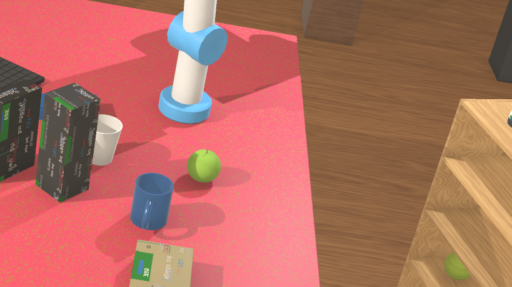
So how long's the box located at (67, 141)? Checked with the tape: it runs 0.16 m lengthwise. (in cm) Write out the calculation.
Real size = 16.0 cm (as stated)
Answer: 16.0 cm
